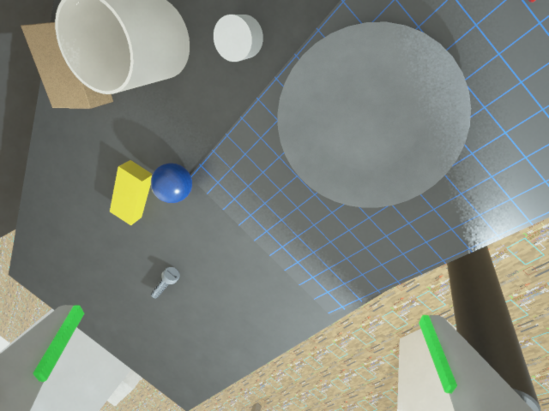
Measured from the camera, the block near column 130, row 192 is 51 cm away.
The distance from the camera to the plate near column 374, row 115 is 36 cm.
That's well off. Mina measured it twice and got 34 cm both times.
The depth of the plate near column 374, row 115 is 34 cm.
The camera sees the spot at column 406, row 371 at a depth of 141 cm.
